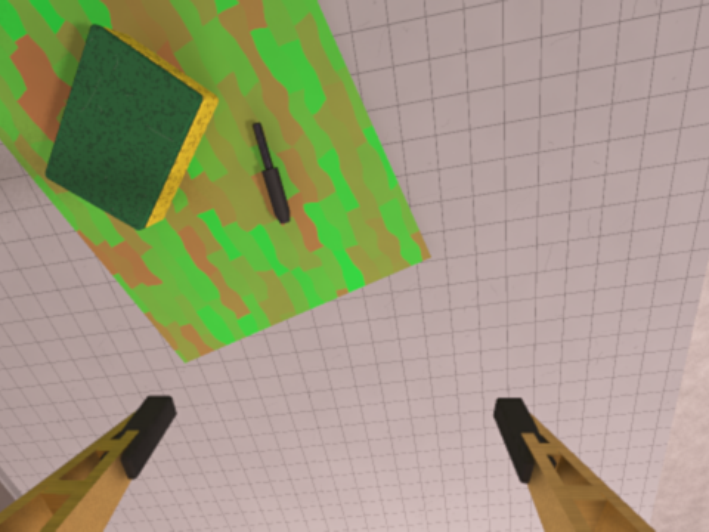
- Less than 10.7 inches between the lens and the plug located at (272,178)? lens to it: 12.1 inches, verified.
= no
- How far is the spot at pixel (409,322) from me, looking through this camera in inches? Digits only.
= 14.9
